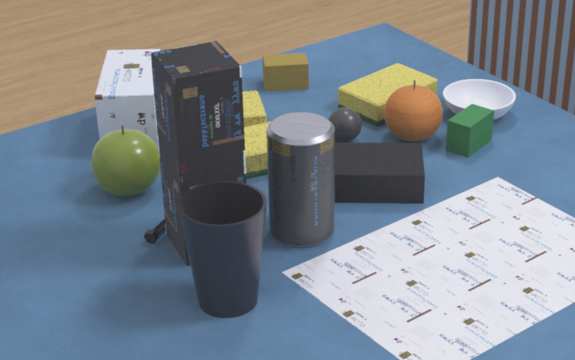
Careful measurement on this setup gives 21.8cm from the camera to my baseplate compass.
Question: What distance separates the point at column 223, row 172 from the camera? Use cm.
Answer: 110.9cm

